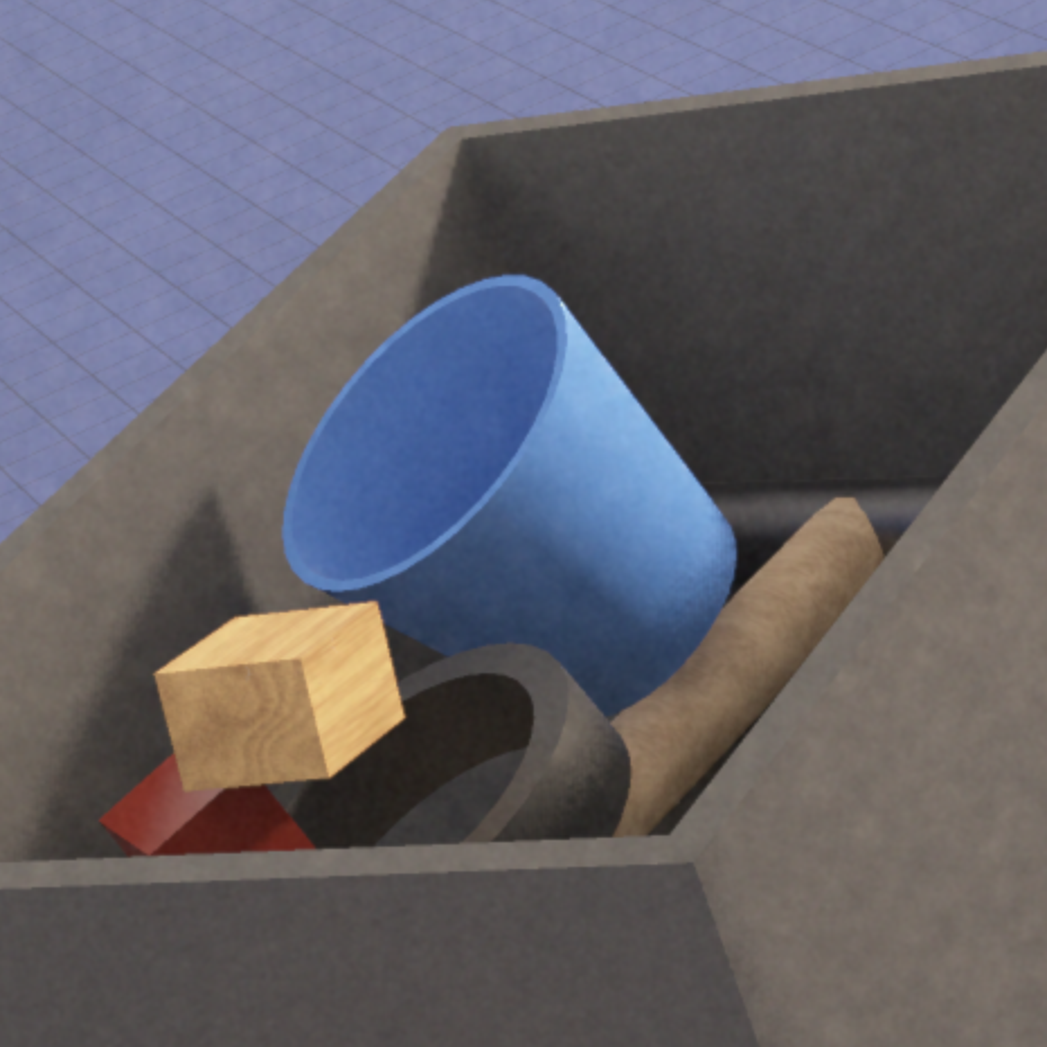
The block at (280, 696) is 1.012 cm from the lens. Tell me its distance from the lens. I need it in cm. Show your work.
1.012 cm can't be right, so I'll go by the picture.
Actual span: about 5.2 cm
Opposite edges: (164, 711), (395, 684)
Apparent span = sqrt((395 - 164)^2 + (711 - 684)^2) = 233 px
Focal length: about 4680 px
Distance = focal length * actual span / apparent span = 4680 * 5.2 / 233 = 104.4 cm
